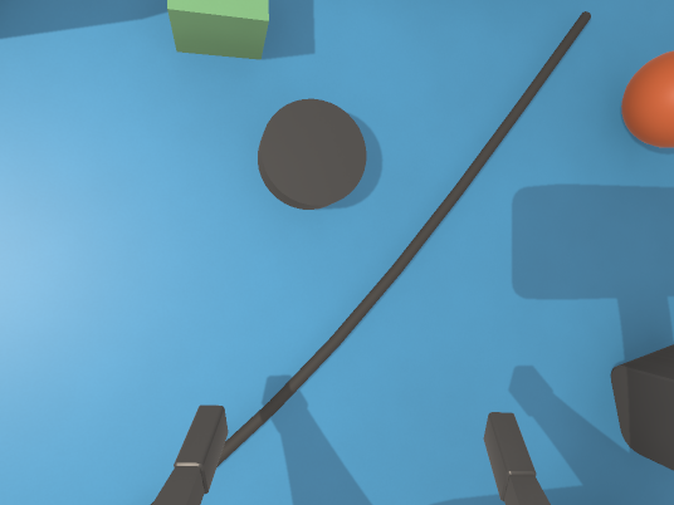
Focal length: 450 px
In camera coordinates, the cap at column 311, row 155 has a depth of 16 centimetres.
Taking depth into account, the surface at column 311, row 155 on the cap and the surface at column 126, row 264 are 7 centimetres apart.
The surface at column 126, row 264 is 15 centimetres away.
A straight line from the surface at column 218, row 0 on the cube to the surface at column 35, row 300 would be 10 centimetres long.
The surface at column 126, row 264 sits 15 centimetres from the camera.
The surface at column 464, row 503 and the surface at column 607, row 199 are 14 centimetres apart.
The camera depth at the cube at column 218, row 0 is 13 centimetres.
